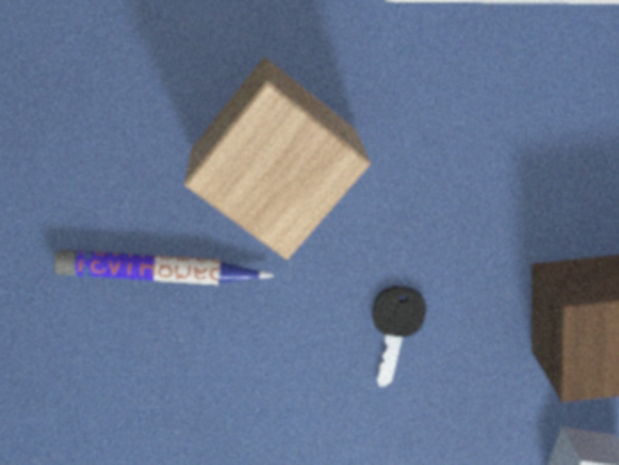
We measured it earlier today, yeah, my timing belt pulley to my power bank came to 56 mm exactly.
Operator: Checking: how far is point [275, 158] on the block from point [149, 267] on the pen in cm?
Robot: Around 8.7 centimeters
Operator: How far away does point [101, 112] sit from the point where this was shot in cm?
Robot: Around 36.9 centimeters
